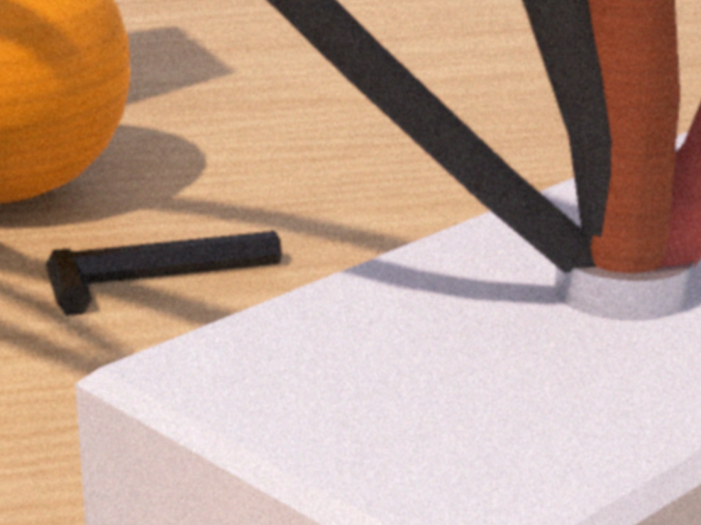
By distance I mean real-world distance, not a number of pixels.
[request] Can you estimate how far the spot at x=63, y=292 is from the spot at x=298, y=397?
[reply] About 23.7 cm.
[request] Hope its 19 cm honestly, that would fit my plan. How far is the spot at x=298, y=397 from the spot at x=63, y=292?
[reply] 23.7 cm
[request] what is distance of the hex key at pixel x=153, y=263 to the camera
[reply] Close to 41.8 cm.
